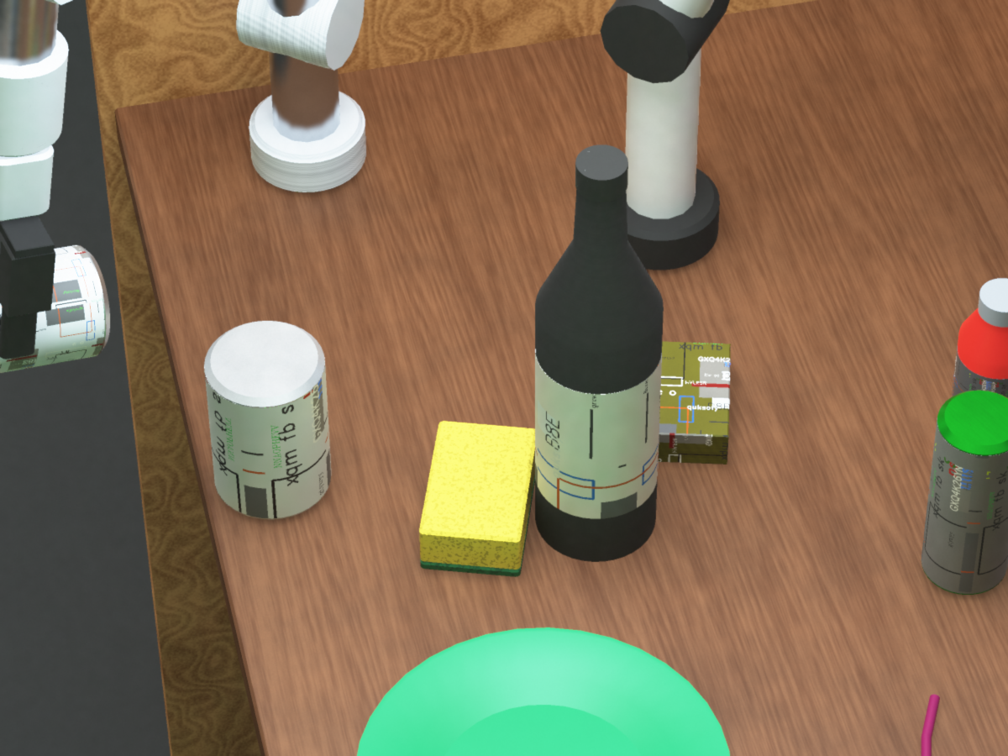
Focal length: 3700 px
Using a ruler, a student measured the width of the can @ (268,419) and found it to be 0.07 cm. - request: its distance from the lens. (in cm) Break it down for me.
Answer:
0.07 cm can't be right, so I'll go by the picture.
Actual size ≈ 7.3 cm
Edges: (209, 425), (327, 415)
Apparent size = √((327 - 209)² + (425 - 415)²) = 118 px
Depth = focal length × actual size / apparent size = 3700 × 7.3 / 118 = 228.9 cm
